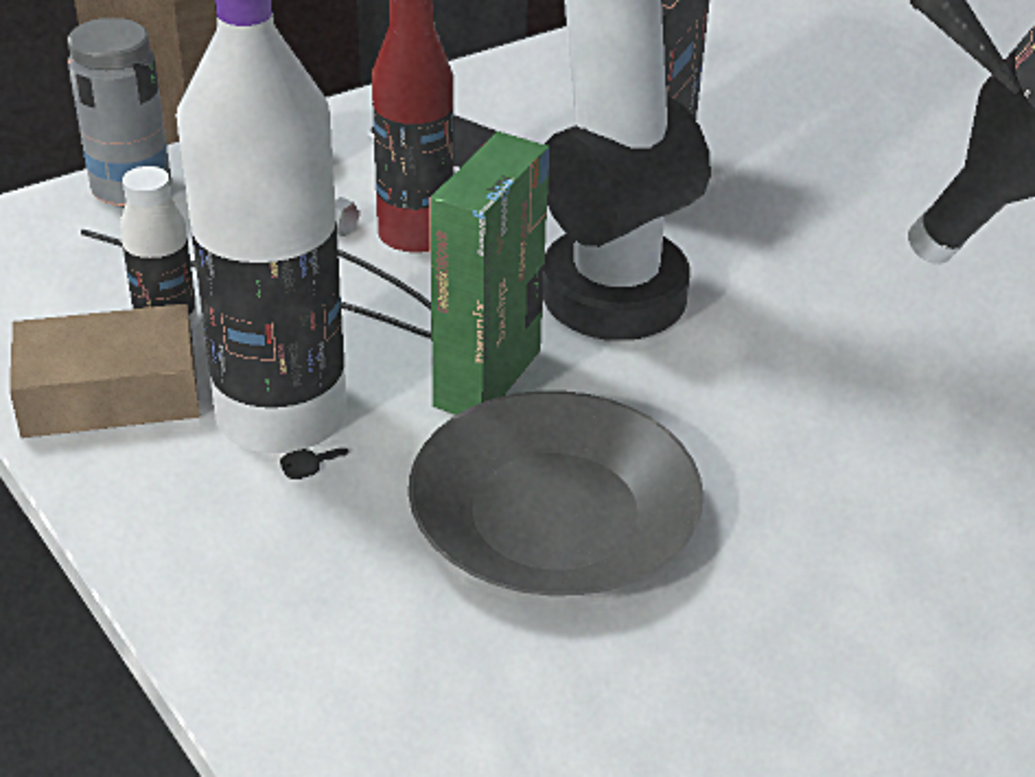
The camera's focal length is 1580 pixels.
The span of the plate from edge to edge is 184 millimetres.
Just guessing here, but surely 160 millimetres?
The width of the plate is 184 millimetres.
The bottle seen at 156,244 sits 1070 millimetres from the camera.
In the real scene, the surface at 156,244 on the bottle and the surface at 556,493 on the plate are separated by 323 millimetres, point to point.
